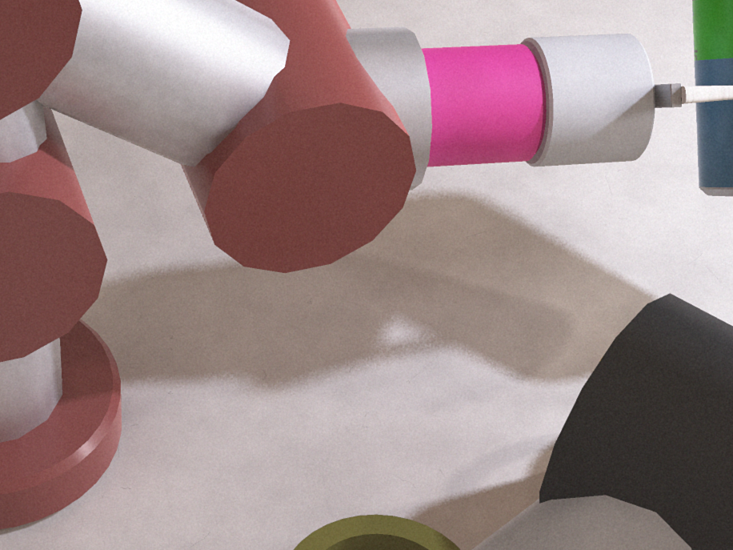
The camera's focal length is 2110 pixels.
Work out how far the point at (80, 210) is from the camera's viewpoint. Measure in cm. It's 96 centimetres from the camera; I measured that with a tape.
96 centimetres
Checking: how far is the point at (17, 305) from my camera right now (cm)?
Approx. 98.2 centimetres
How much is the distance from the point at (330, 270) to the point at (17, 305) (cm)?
Approx. 28.1 centimetres
